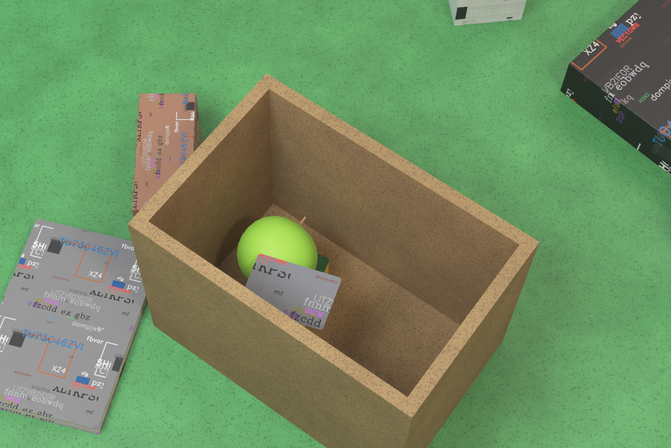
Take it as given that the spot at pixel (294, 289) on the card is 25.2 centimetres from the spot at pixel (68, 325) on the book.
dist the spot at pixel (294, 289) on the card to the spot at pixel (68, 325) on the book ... 25.2 centimetres
